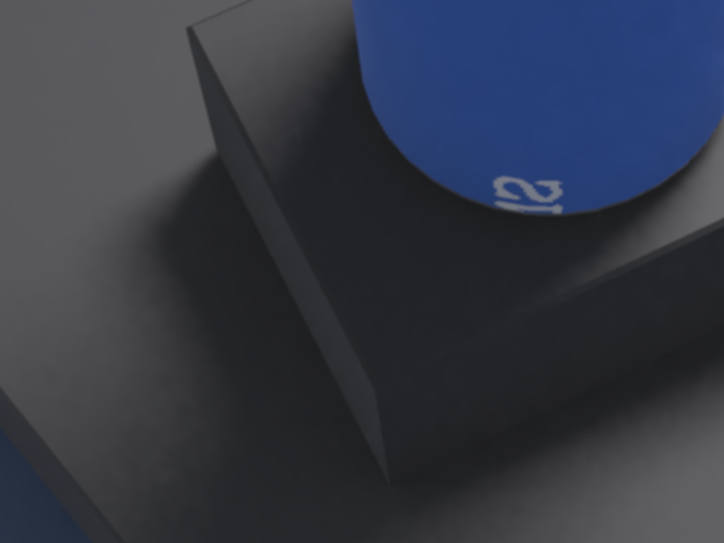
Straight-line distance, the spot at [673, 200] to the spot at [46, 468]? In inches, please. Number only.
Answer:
4.4
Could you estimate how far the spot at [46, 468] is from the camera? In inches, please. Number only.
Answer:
15.8
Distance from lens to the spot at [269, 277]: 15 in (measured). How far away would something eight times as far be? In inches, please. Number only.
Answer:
120
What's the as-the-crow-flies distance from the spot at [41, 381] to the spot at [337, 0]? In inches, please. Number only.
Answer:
2.8
